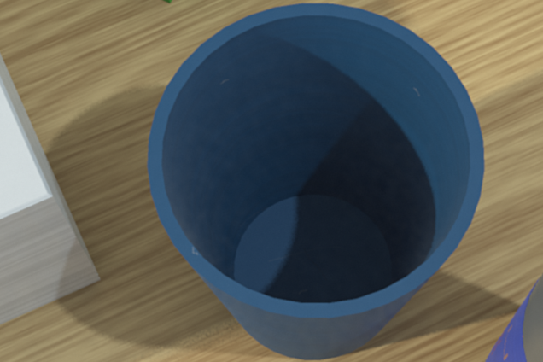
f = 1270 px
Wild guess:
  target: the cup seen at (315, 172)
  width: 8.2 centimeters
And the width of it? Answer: The width of the cup seen at (315, 172) is 7 centimeters.
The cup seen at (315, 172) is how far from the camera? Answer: The range from the camera to the cup seen at (315, 172) is 34.1 centimeters.
